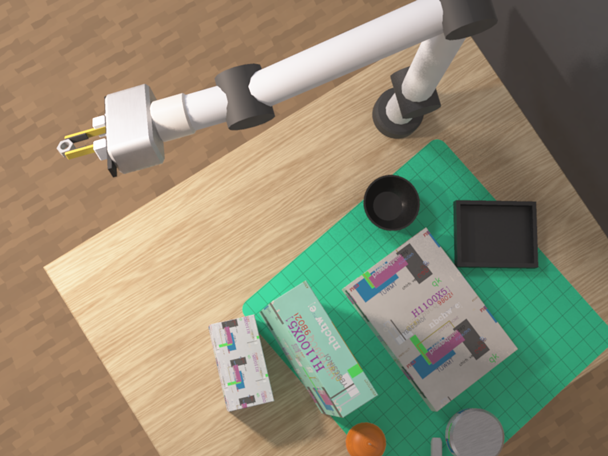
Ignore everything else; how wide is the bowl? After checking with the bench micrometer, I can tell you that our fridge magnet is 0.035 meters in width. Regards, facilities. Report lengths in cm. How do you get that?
Depth ≈ 168.2 cm
Edge pixels: (363, 202), (419, 202)
Apparent size = 419 − 363 = 56 px
Focal length ≈ 1070 px
True size = depth × apparent size / focal length = 168.2 × 56 / 1070 = 8.8 cm
